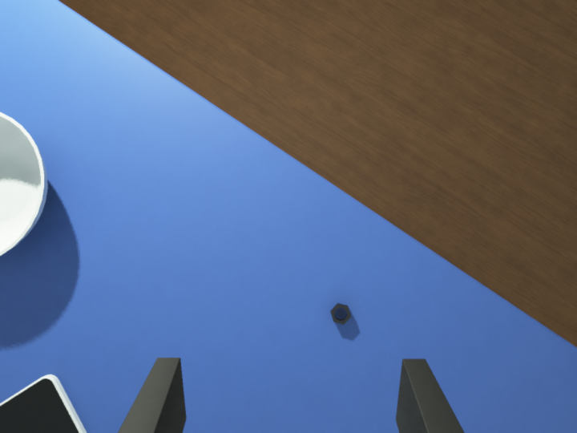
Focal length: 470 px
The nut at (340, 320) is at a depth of 408 millimetres.
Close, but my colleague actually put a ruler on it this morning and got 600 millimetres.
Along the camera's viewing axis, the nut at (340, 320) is 600 millimetres out.
